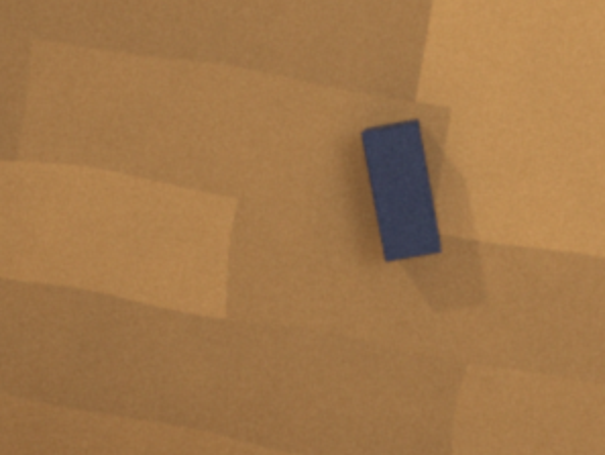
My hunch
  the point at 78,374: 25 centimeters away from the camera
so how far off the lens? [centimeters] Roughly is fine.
approx. 36 centimeters
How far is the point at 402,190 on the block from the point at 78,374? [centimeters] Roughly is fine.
approx. 17 centimeters
